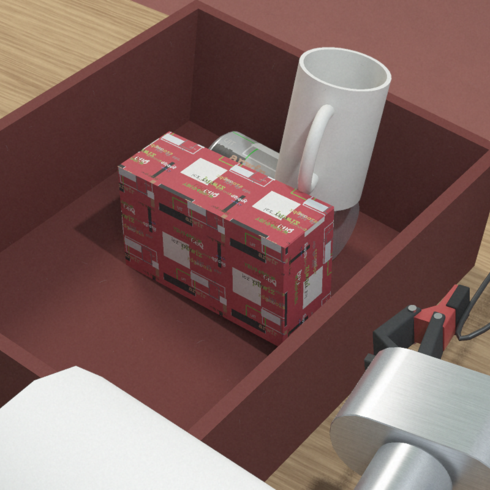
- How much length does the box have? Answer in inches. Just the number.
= 6.8
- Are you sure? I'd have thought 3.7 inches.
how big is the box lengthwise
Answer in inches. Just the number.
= 6.8
